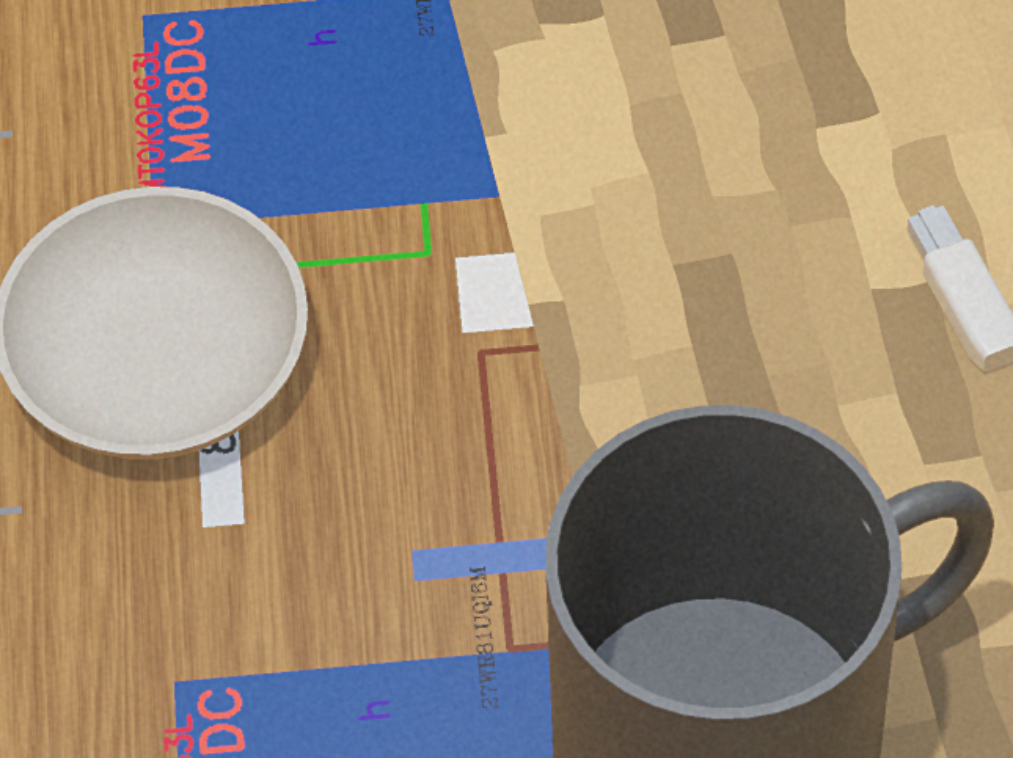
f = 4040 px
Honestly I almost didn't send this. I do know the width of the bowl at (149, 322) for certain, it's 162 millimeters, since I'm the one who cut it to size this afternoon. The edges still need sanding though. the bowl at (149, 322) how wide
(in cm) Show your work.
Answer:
Physical size ~ 16.2 cm, as given
No estimate is needed, so the answer is 16.2 cm.
